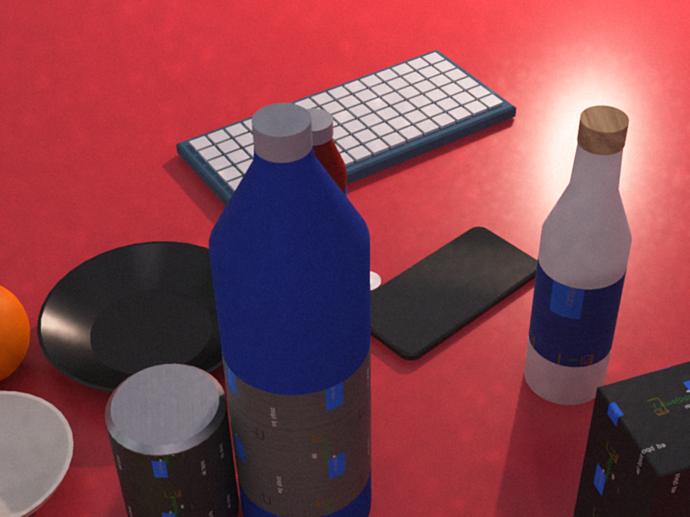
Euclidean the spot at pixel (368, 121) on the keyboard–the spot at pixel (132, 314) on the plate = 12.3 in.
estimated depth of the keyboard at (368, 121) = 42.9 in.
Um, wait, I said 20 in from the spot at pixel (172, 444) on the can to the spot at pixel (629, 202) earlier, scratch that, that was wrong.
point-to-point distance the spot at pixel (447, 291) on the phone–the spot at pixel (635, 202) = 8.4 in.
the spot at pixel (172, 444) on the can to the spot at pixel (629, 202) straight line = 20.3 in.
